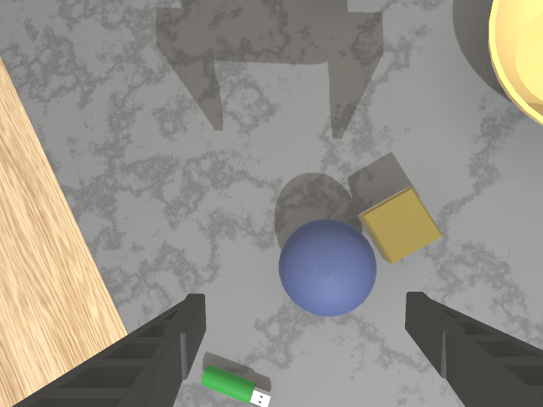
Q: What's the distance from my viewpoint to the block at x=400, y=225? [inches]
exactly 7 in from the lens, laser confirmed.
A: 7
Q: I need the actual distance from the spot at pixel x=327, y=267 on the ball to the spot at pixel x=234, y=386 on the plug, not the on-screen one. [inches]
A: 4
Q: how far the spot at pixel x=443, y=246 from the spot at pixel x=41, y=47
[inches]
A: 11
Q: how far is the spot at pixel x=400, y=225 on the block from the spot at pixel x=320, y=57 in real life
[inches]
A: 4
